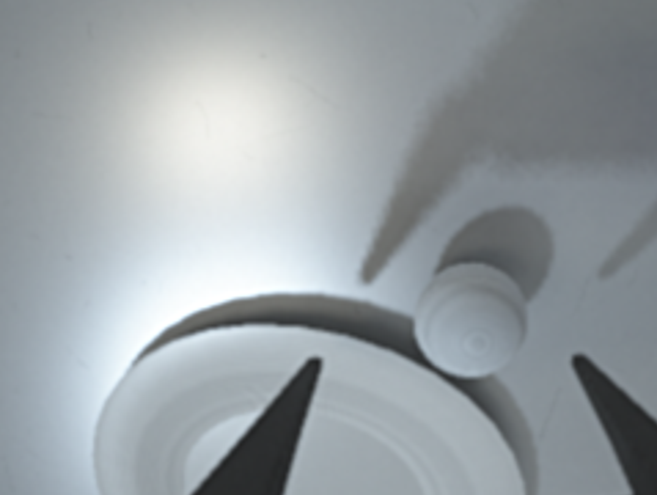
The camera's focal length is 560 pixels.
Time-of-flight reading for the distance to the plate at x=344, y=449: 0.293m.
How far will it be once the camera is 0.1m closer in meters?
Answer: 0.193m.
